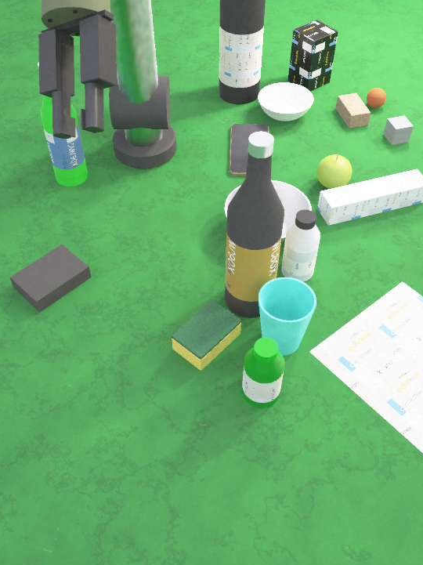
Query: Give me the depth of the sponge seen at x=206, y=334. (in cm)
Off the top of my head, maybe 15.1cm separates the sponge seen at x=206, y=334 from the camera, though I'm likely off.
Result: ~86.2cm
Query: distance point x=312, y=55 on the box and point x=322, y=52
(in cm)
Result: ~2.9cm
